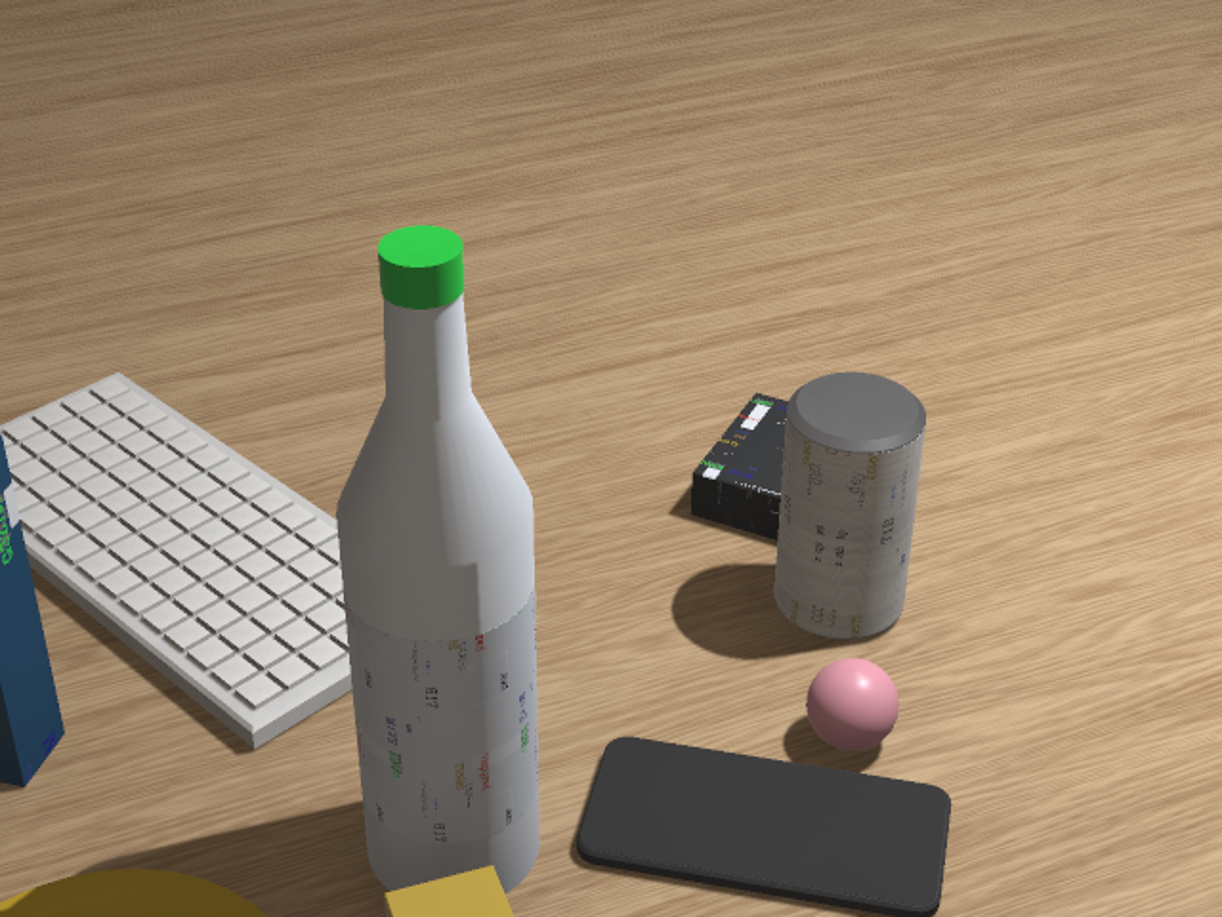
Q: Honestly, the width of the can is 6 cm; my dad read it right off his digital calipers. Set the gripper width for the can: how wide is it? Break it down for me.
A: Real size ≈ 6.0 cm, as given
No estimate is needed, so the answer is 6.0 cm.
